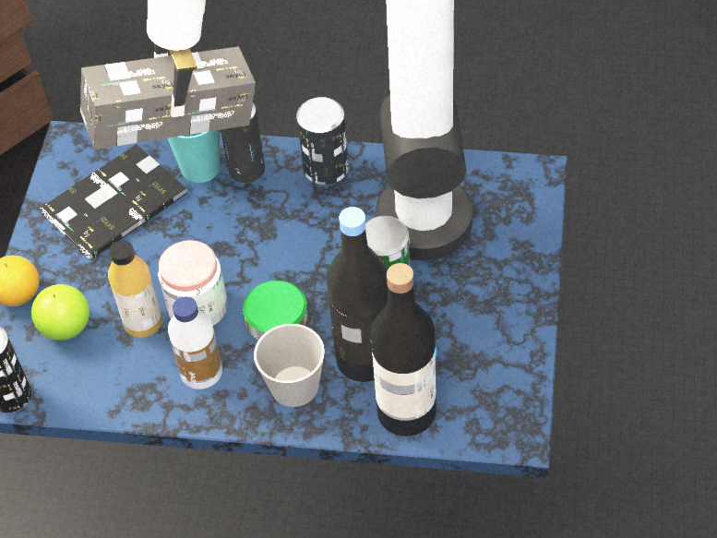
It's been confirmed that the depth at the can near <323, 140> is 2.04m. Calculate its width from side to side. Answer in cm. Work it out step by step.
Distance from the camera = 204.0 cm (from the question)
Opposite edges: (300, 143), (345, 138)
Span in pixels = √((345 − 300)² + (143 − 138)²) = 45 px
Focal length ≈ 1460 px
Physical span = distance from the camera × span in pixels ÷ focal length = 204.0 × 45 ÷ 1460 = 6.3 cm
